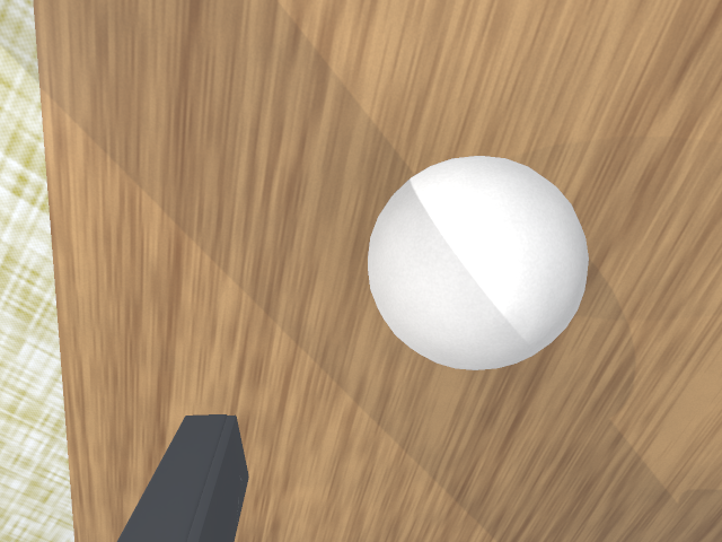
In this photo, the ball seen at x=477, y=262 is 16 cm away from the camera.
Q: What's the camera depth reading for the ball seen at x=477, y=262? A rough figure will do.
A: 16 cm
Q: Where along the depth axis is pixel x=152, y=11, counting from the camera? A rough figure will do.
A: 20 cm
